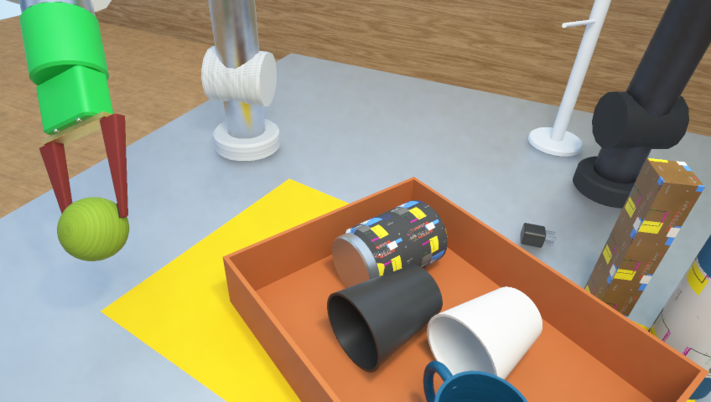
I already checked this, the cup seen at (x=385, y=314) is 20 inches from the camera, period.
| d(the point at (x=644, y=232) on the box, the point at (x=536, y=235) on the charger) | 9 inches |
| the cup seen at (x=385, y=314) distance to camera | 20 inches |
